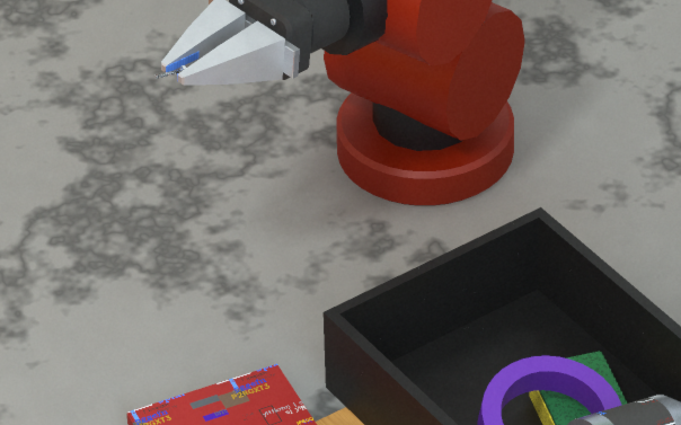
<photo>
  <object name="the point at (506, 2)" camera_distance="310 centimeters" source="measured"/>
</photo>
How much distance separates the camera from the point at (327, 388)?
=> 274 centimeters.
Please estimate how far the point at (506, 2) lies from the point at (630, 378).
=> 47 centimeters.
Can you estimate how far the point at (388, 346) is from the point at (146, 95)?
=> 38 centimeters.
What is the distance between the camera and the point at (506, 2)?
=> 310 centimeters.
